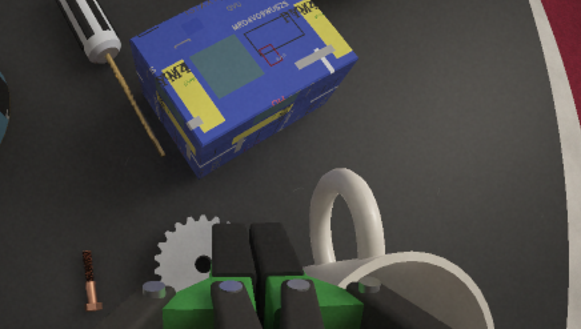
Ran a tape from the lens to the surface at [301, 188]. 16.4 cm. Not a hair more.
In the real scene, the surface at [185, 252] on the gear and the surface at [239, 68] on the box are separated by 6.2 cm, point to point.
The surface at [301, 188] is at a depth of 16.4 cm.
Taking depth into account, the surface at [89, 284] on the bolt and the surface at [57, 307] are 1.7 cm apart.
